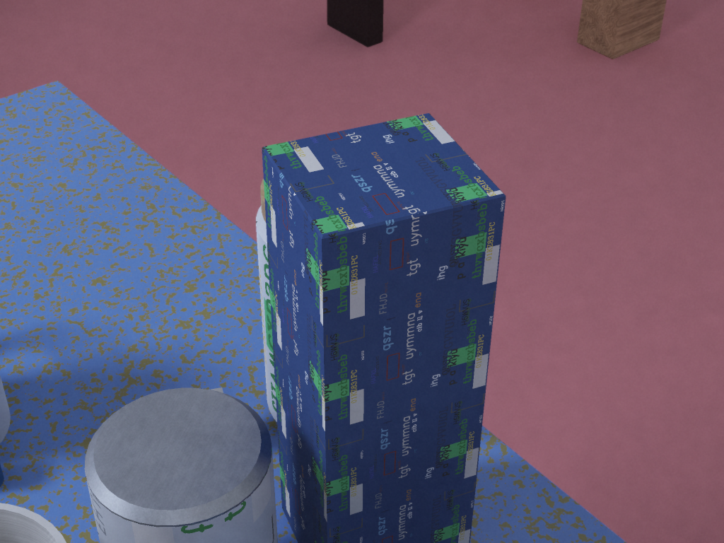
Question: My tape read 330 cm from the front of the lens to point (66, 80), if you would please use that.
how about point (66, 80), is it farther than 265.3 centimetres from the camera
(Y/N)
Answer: Y

